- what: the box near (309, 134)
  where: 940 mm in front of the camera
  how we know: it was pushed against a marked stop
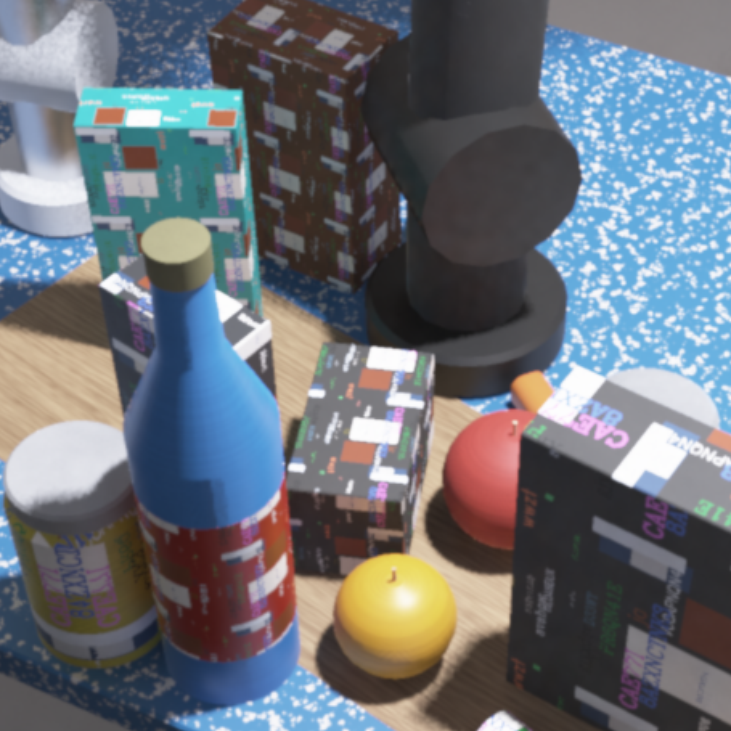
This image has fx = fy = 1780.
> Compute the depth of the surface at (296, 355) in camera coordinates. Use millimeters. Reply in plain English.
The surface at (296, 355) sits 968 mm from the camera.
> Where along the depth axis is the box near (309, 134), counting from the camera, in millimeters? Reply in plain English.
Relative to the camera, the box near (309, 134) sits at a depth of 940 mm.
